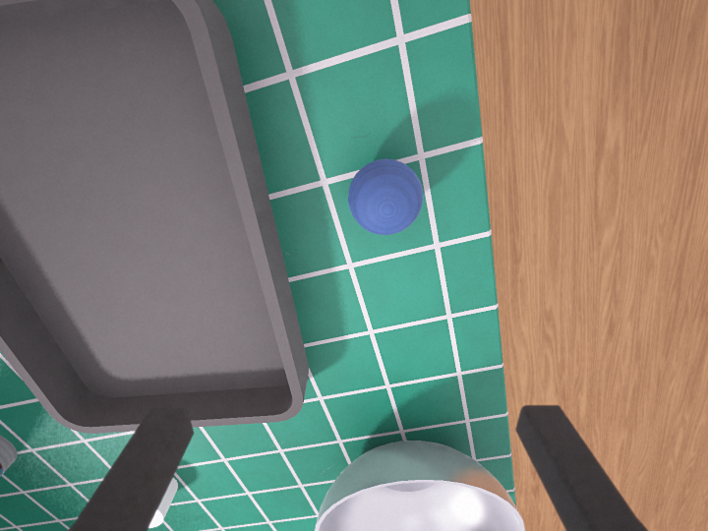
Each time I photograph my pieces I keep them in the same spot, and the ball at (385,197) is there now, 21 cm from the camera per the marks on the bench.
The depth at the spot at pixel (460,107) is 23.1 cm.
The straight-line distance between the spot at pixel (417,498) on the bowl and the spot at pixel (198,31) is 51.1 cm.
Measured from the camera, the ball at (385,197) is 21 cm away.
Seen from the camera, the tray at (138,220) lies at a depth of 26.8 cm.
